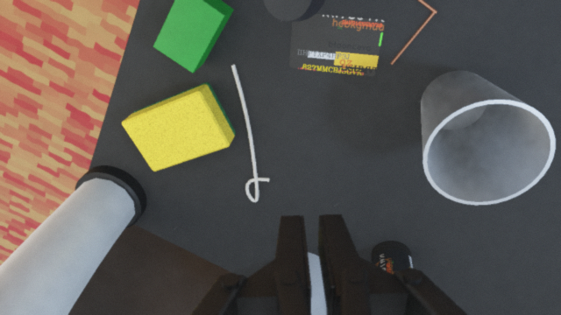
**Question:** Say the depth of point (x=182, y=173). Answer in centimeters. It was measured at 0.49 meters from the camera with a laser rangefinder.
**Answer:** Seen from the camera, point (x=182, y=173) lies at a depth of 49 centimeters.

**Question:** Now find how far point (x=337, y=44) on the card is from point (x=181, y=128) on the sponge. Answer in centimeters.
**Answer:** As the crow flies, point (x=181, y=128) on the sponge to point (x=337, y=44) on the card is 18.4 centimeters.

